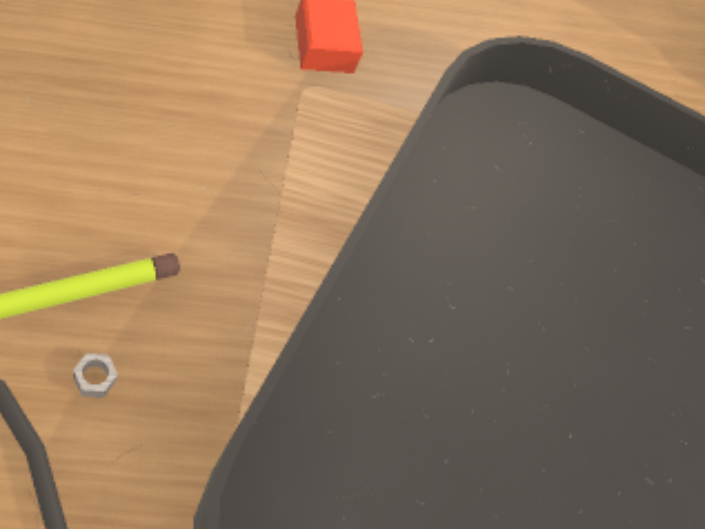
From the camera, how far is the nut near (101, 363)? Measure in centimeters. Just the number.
30.4

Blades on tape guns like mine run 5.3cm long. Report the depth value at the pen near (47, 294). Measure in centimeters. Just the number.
30.5

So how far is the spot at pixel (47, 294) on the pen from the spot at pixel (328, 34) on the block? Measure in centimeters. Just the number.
16.7

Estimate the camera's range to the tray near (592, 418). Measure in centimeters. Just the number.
35

